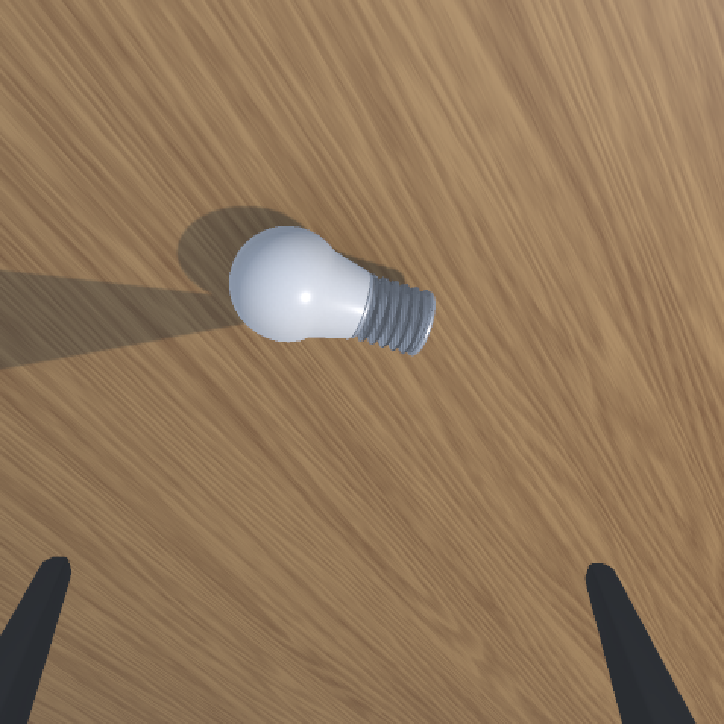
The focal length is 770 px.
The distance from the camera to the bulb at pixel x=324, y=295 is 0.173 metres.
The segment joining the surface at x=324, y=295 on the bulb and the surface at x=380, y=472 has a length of 0.088 metres.
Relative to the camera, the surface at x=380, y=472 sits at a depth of 0.245 metres.
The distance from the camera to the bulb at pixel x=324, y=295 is 0.173 metres.
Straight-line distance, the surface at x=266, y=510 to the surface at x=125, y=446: 0.051 metres.
